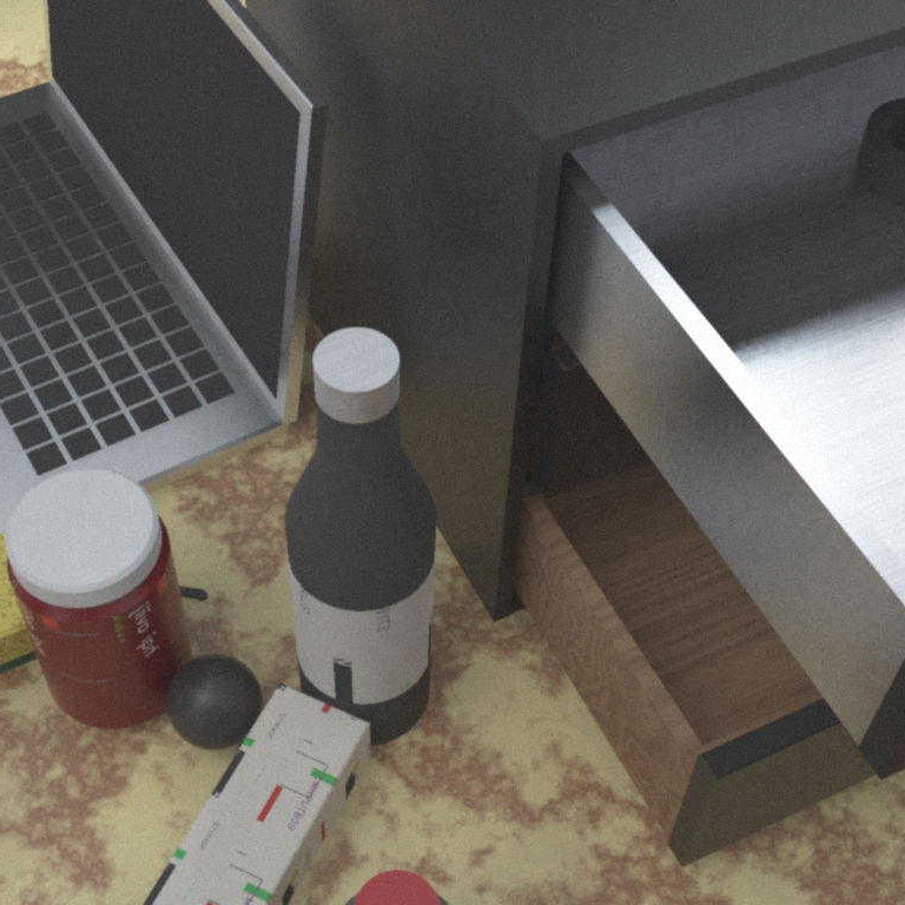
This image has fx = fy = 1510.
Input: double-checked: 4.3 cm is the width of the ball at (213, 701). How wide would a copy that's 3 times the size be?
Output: 12.9 cm
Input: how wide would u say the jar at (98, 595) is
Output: 6.8 cm
